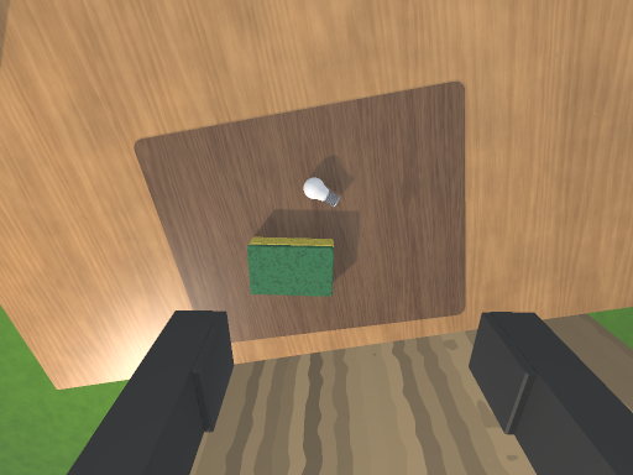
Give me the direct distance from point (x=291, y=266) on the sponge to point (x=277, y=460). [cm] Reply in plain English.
Close to 46.6 centimetres.

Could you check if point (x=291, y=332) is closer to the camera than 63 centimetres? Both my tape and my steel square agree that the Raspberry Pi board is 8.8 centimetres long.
Yes

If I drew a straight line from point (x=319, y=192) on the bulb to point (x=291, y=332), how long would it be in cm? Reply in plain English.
Looks like 20.2 centimetres.

